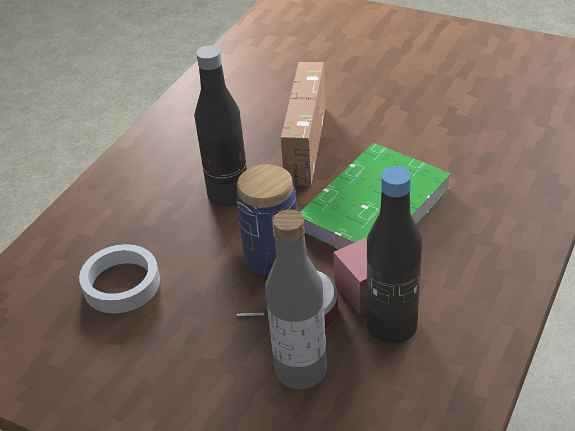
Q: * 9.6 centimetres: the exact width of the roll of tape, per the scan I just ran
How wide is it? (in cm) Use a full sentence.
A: For the roll of tape, the width is 9.6cm.
